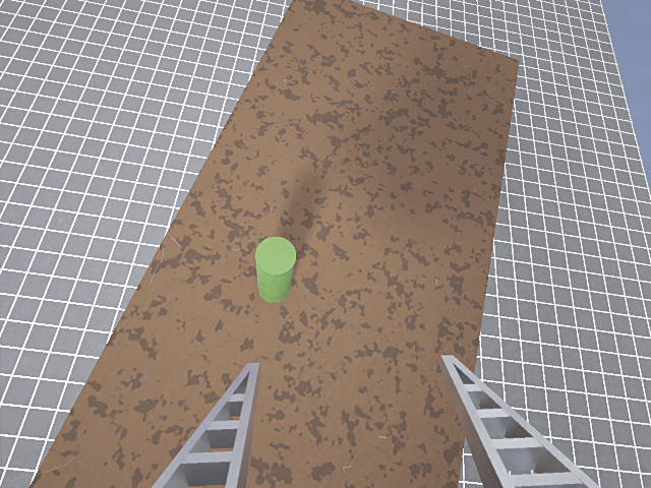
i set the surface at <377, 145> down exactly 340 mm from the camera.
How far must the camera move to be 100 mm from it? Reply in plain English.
That comes to 240 mm.
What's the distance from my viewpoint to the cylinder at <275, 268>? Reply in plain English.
The depth of the cylinder at <275, 268> is 212 mm.
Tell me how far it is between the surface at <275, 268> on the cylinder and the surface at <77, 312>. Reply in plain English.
Between the surface at <275, 268> on the cylinder and the surface at <77, 312>, the distance is 147 mm.
